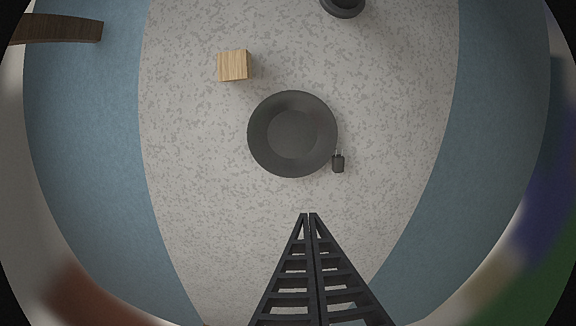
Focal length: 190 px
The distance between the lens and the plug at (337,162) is 36.7 centimeters.
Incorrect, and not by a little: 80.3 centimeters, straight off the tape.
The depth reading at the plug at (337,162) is 80.3 centimeters.
